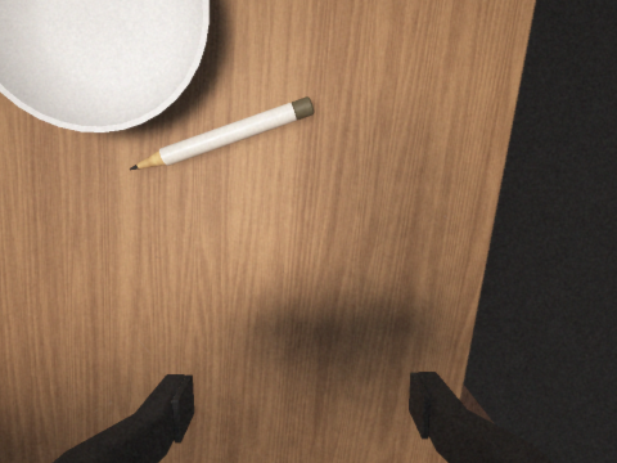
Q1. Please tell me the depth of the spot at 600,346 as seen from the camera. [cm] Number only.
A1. 50.1

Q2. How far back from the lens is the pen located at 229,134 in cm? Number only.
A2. 20.5

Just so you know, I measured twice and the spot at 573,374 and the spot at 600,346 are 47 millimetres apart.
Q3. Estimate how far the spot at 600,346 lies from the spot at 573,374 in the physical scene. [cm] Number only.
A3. 4.7

